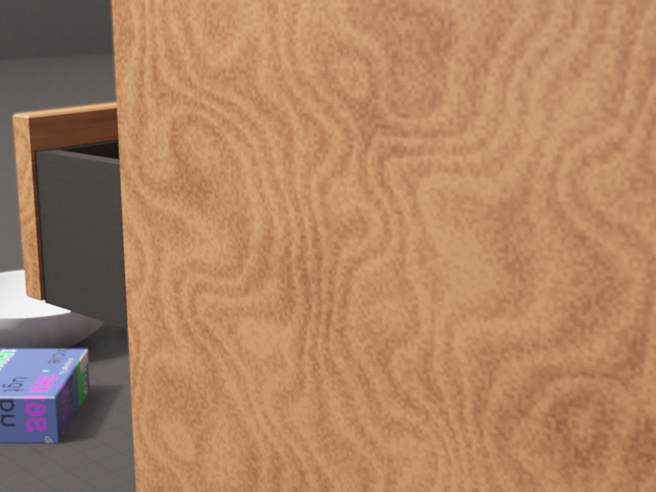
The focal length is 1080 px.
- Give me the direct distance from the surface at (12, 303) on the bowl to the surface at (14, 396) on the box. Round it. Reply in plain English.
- Somewhere around 23 cm.
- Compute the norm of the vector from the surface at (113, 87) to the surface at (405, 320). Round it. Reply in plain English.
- It comes to 255 cm.
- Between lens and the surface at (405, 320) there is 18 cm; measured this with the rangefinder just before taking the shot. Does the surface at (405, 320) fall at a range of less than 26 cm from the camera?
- Yep.
